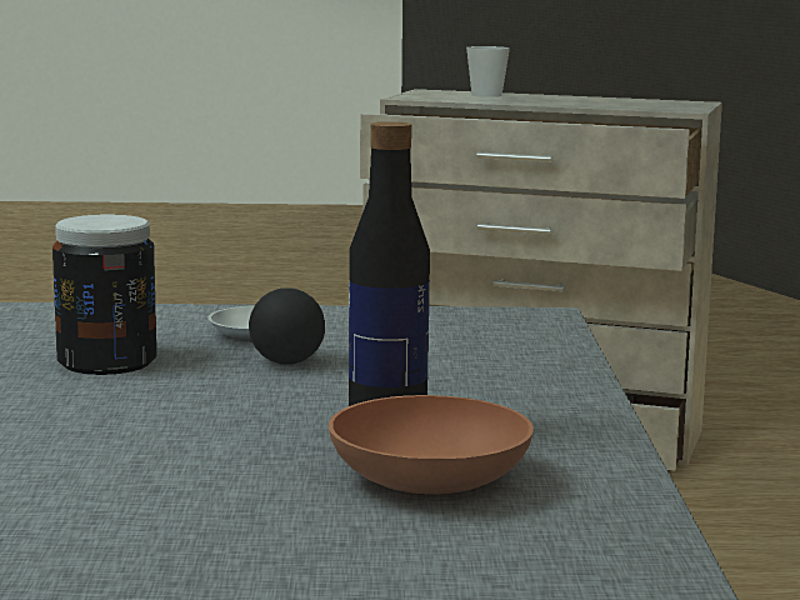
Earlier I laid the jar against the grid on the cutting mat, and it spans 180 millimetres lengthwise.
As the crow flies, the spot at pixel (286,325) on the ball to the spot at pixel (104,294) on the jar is 203 millimetres.
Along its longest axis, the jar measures 180 millimetres.
